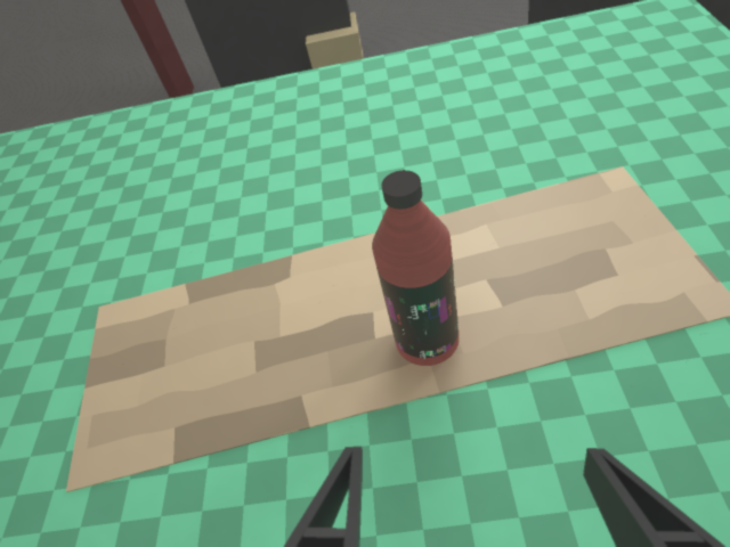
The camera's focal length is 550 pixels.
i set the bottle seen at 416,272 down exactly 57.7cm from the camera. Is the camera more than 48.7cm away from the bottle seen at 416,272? Yes
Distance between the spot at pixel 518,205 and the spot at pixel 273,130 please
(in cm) 55.5
